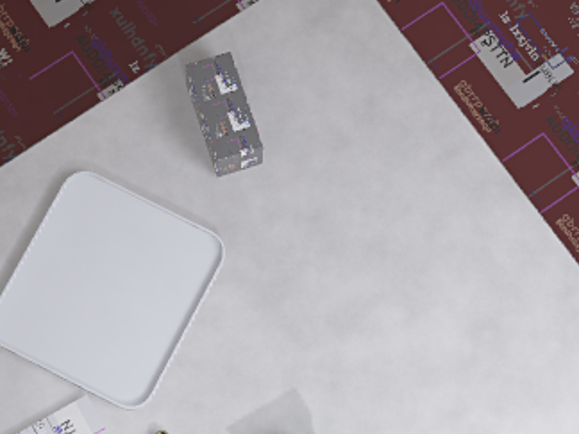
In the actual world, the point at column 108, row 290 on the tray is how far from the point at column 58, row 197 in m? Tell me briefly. Roughly 0.14 m.
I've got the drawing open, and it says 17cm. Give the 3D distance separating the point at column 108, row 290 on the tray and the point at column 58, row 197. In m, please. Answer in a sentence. It's 0.17 m, as stated.
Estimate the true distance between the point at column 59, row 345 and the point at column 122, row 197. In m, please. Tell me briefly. Straight line: 0.26 m.
